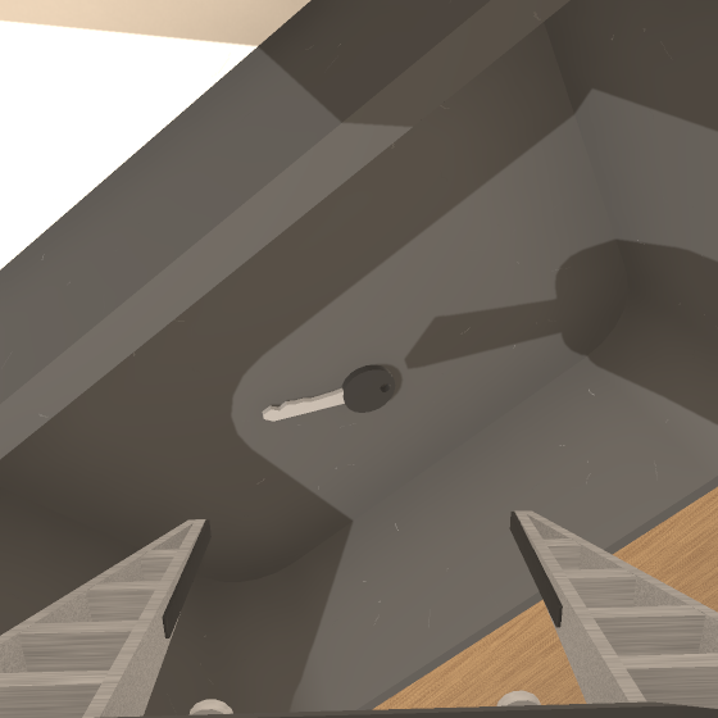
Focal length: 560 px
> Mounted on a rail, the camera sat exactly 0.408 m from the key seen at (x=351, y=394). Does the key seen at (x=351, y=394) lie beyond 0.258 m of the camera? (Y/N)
Y
